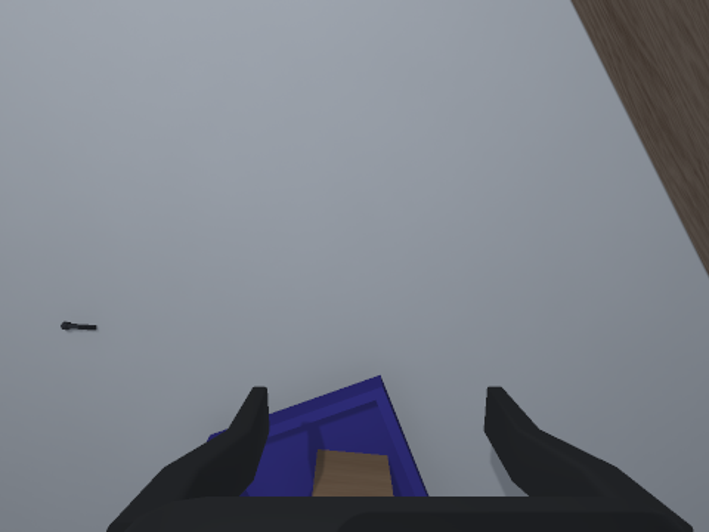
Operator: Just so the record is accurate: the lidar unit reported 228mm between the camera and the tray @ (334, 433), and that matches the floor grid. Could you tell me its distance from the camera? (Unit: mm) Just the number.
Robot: 228
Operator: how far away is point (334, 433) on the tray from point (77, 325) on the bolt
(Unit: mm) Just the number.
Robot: 161
